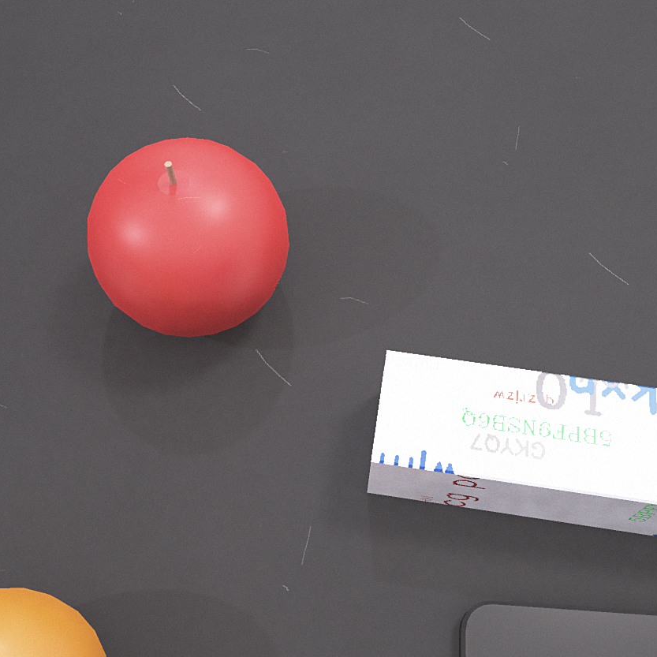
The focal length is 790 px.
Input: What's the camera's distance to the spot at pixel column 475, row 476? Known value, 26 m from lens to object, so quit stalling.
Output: It looks closer to 26.5 centimeters, so I'd double-check that 26 m.
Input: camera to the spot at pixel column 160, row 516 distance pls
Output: 30 centimeters
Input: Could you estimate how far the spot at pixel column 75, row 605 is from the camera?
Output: 28.5 centimeters
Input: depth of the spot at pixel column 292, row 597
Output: 28.6 centimeters
